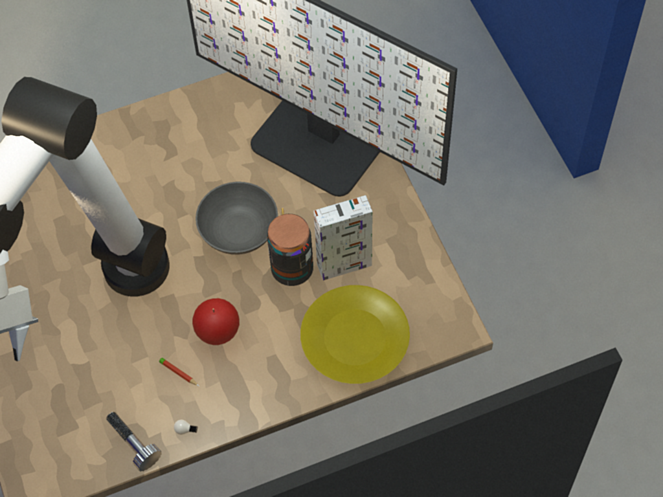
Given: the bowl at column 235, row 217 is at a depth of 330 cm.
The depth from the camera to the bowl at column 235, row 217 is 330 cm.
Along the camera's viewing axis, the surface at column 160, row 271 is 318 cm out.
